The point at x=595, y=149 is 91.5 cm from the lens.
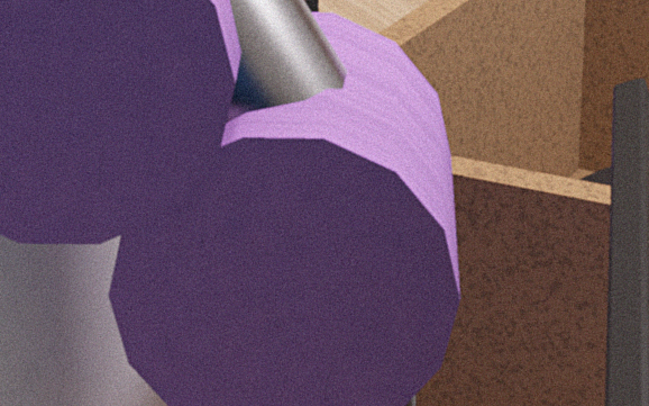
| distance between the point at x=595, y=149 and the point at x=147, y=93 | 45.3 cm |
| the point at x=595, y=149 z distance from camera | 91.5 cm |
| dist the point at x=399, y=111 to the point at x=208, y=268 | 6.3 cm |
